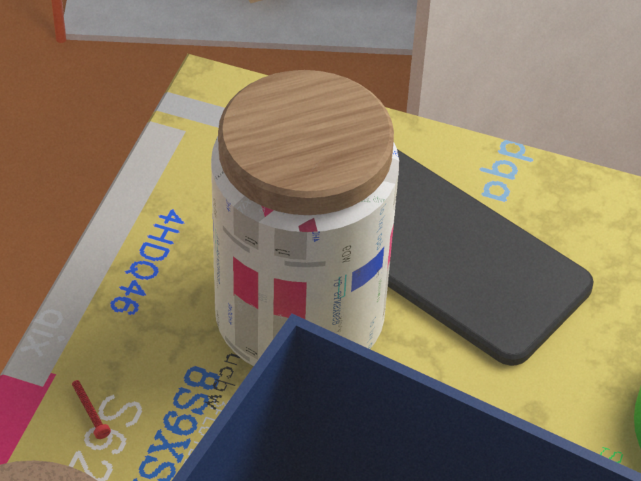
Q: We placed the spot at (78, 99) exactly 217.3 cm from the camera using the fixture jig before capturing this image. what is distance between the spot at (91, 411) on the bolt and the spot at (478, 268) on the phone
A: Straight line: 20.2 cm.
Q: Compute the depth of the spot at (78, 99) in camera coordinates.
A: Depth: 217.3 cm.
